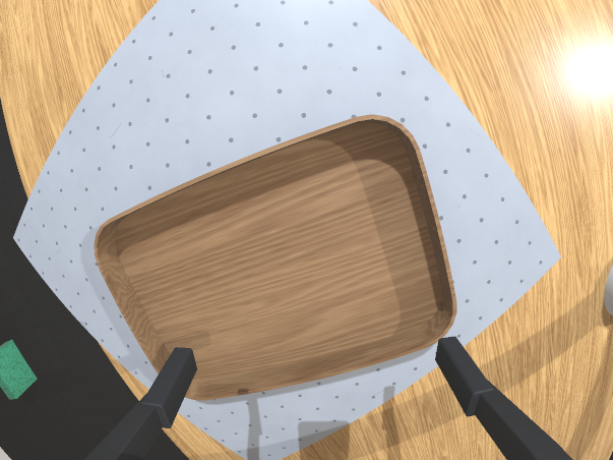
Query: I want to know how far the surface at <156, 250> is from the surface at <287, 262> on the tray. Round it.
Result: 4 in
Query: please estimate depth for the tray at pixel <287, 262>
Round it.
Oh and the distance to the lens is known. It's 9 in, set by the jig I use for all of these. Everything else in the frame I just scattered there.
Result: 9 in
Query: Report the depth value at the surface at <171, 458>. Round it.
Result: 57 in
